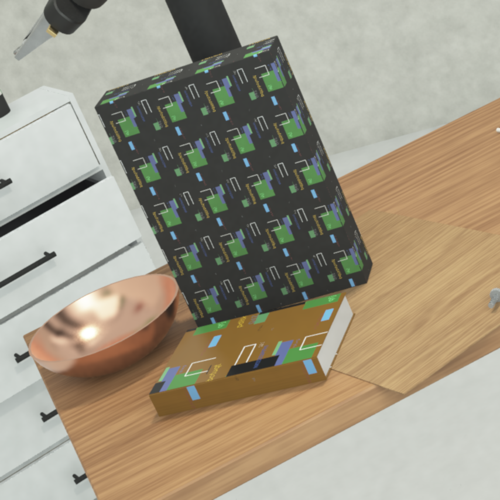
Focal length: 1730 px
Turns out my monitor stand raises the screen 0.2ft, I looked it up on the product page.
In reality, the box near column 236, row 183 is 0.7ft wide.
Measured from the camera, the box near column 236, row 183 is 6.1ft away.
